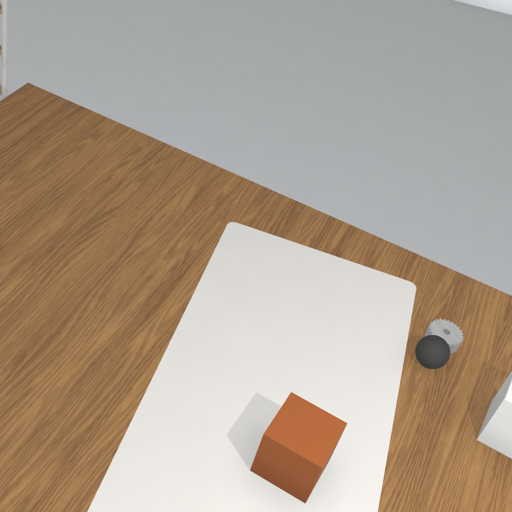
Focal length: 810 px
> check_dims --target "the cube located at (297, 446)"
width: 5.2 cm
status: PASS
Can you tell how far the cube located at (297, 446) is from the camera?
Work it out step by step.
True size = 5.2 cm, as given
Edge pixels: (266, 429), (327, 463)
Size in pixels = √((327 − 266)² + (463 − 429)²) = 70 px
Depth = focal length × true size / size in pixels = 810 × 5.2 / 70 = 60.2 cm
